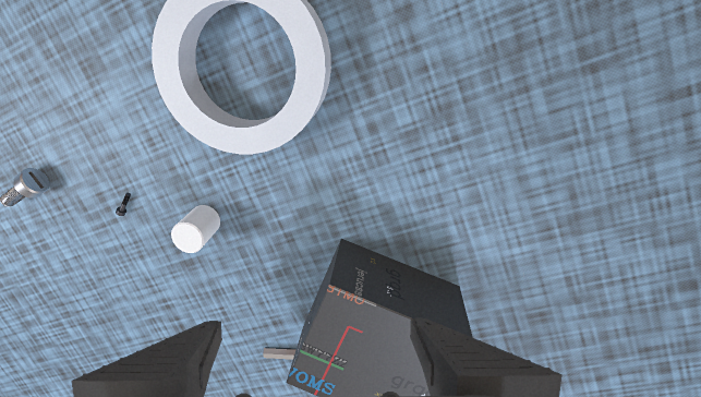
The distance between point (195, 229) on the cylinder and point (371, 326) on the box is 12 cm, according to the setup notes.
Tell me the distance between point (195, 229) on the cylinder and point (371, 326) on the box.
12 cm
